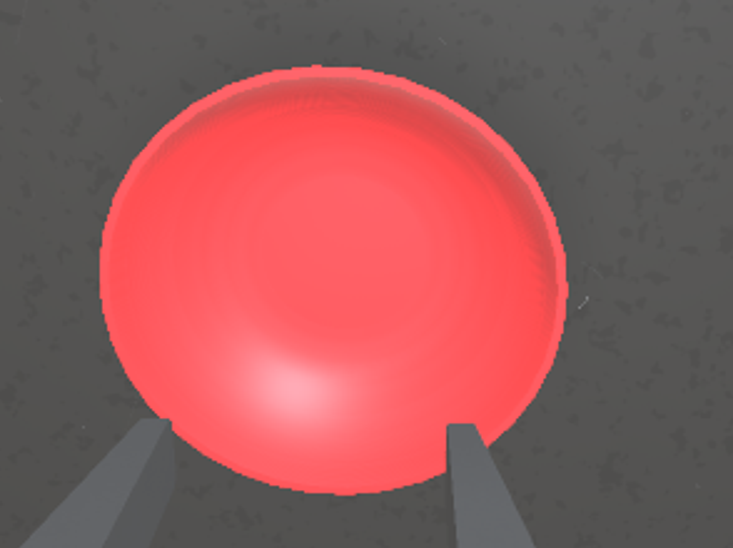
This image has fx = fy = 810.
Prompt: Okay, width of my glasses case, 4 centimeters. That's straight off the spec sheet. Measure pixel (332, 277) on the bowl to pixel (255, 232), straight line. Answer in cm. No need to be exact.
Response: About 3 centimeters.

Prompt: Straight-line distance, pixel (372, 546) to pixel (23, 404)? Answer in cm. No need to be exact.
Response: About 16 centimeters.

